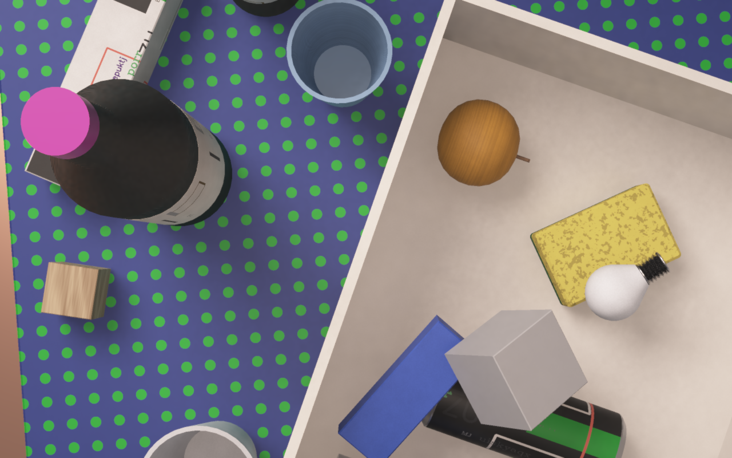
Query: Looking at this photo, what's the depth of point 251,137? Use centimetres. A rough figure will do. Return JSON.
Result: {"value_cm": 75}
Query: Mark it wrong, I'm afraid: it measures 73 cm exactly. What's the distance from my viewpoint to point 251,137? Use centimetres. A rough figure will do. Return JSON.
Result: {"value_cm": 73}
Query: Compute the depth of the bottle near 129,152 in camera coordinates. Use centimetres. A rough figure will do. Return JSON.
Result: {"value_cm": 50}
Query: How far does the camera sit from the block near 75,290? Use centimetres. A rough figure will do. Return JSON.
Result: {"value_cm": 69}
